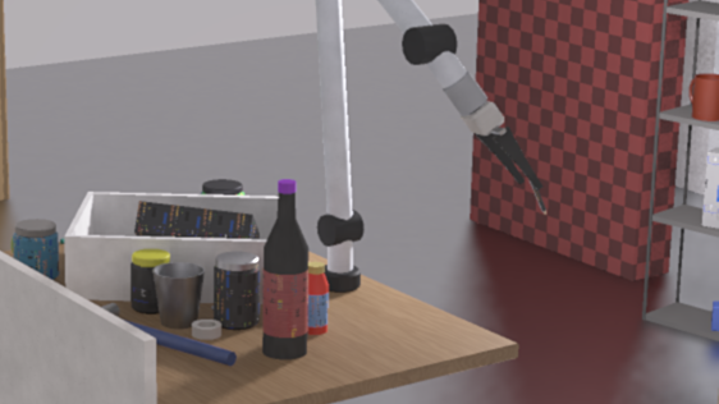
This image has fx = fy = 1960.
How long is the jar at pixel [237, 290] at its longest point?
13 centimetres
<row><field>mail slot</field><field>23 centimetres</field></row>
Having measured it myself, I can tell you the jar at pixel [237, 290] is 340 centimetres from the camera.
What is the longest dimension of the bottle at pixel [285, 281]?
31 centimetres
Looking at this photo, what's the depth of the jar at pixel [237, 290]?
340 centimetres
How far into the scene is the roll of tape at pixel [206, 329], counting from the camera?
337 centimetres
